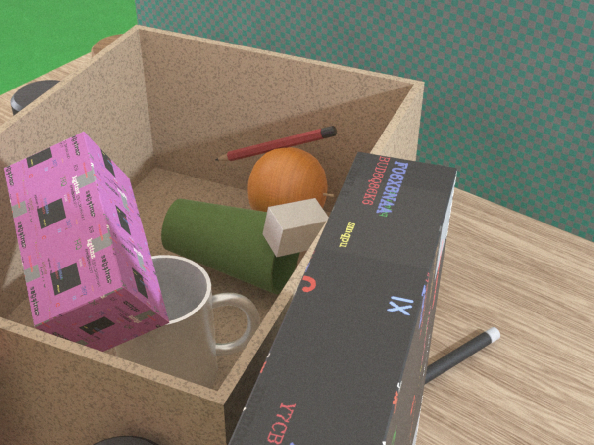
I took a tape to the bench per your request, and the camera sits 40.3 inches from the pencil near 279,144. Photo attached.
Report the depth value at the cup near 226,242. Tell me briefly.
That's 37.4 inches.

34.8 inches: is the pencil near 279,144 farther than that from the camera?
Yes.

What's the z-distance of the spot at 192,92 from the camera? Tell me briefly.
43.8 inches.

